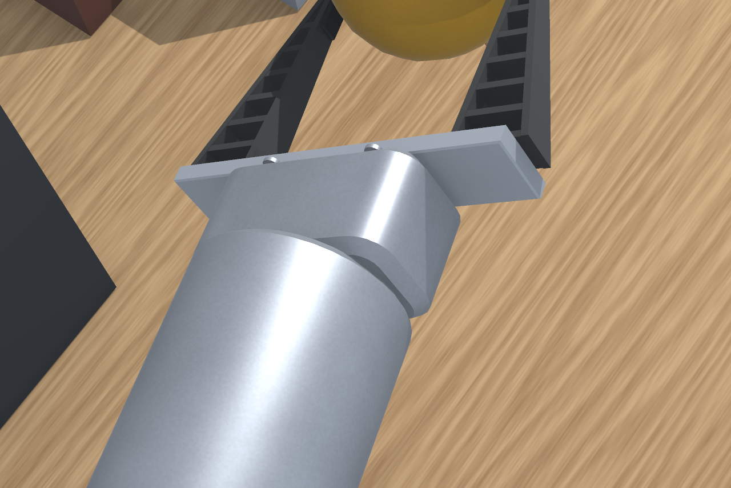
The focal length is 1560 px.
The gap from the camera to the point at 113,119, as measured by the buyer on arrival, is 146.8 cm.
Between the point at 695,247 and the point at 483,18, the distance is 100.3 cm.
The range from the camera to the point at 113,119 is 146.8 cm.
